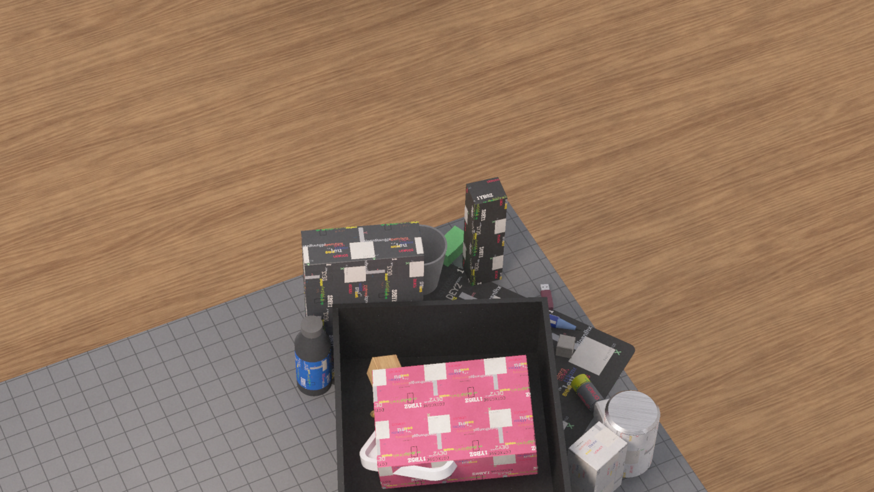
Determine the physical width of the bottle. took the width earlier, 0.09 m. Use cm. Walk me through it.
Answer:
Real size: about 9.0 cm, as given
No estimate is needed, so the answer is 9.0 cm.
